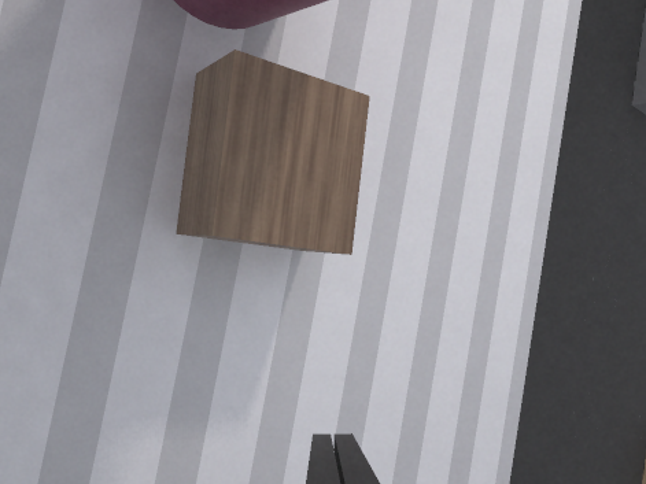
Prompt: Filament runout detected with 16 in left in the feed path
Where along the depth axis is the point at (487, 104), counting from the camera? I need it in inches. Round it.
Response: 11

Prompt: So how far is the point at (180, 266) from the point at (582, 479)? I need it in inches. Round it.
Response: 67

